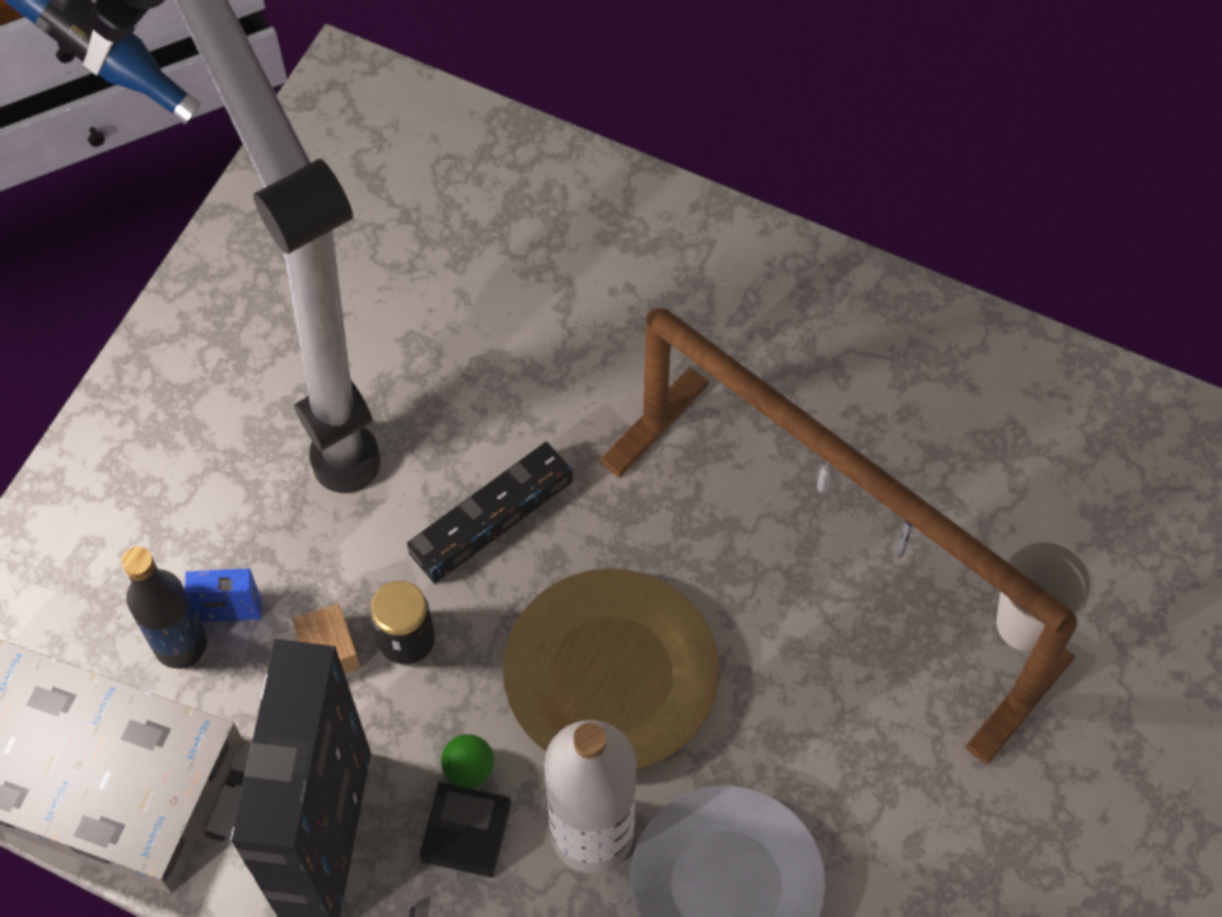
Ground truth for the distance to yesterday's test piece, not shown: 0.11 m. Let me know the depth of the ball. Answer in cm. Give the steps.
Physical size ≈ 5.4 cm
Edge pixels: (448, 780), (485, 743)
Size in the image = √((485 - 448)² + (780 - 743)²) = 52 px
Focal length ≈ 2070 px
Depth = focal length × physical size / size in the image = 2070 × 5.4 / 52 = 215.0 cm
